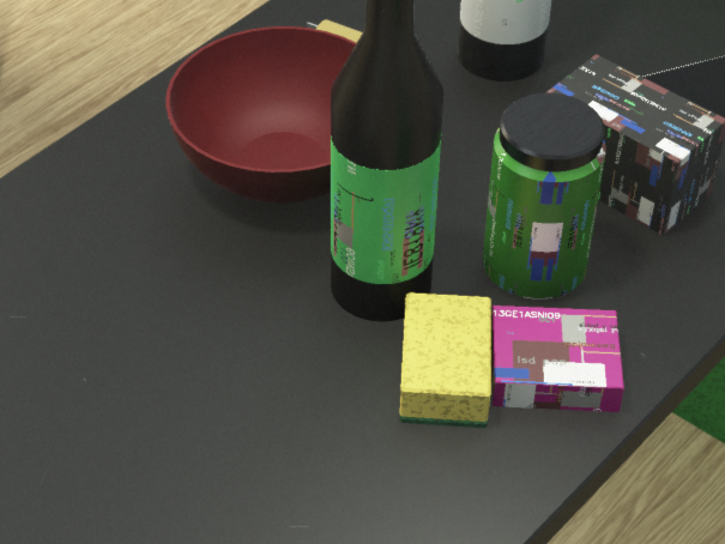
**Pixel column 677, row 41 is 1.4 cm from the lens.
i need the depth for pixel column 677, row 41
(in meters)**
1.4 cm can't be right. It looks like about 1.412 metres.

